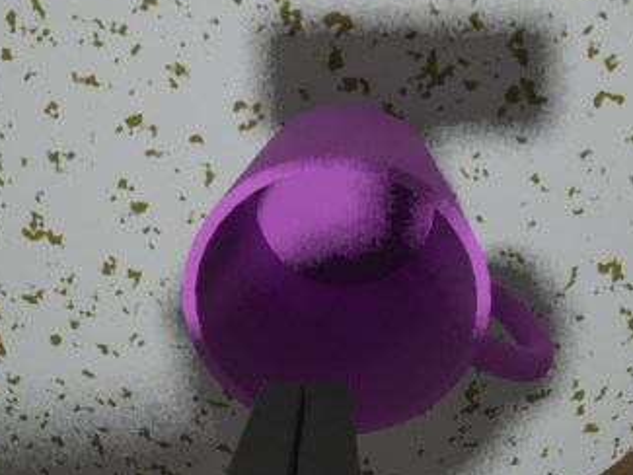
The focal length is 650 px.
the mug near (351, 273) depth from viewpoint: 23.7 cm
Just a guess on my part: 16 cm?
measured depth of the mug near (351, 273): 23.7 cm
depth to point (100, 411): 27.1 cm
